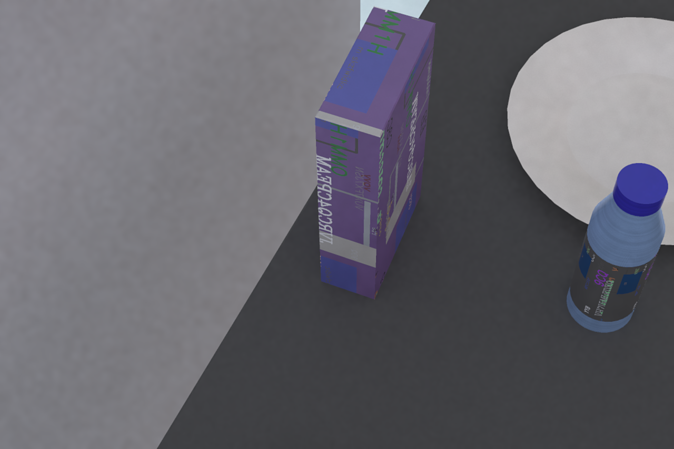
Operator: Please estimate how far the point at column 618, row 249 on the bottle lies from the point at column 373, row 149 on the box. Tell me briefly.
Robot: About 16.7 cm, straight-line.
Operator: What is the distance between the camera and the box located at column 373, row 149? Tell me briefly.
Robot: About 67.3 cm.
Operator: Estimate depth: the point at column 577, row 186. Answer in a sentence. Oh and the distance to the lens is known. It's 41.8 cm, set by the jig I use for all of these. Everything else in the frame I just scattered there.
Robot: The depth is 41.8 cm.
